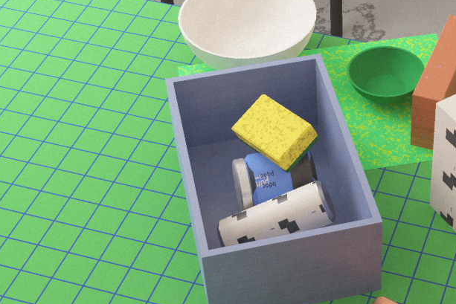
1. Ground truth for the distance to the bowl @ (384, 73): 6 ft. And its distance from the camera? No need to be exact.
6 ft
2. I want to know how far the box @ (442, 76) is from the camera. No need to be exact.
around 5 ft
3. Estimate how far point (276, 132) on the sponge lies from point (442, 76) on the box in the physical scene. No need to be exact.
around 1 ft
